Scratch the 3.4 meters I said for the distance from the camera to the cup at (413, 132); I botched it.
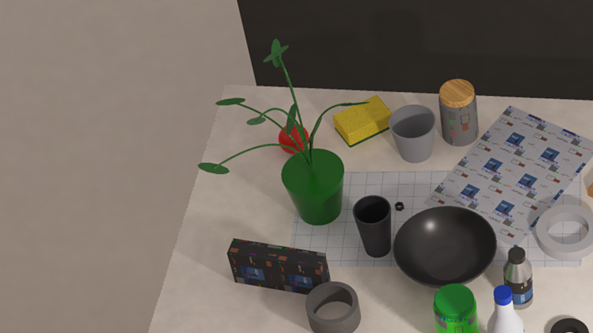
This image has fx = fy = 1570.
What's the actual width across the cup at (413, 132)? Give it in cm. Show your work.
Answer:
Depth: about 300.5 cm
Edges: (391, 133), (434, 133)
Span in pixels = 434 - 391 = 43 px
Actual span = depth * span in pixels / focal length = 300.5 * 43 / 1570 = 8.2 cm
